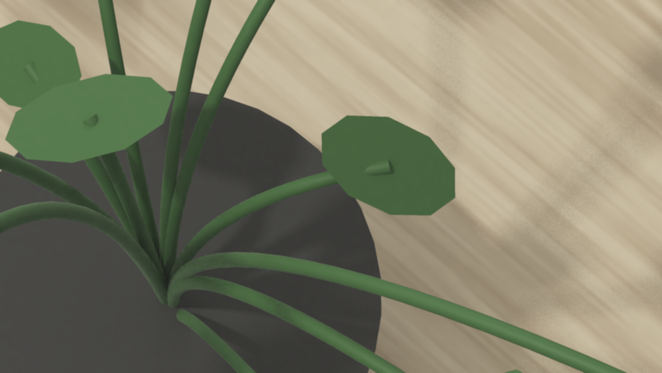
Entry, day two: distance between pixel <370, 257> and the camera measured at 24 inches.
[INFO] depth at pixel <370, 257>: 24 inches
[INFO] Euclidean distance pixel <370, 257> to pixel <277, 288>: 1 inch
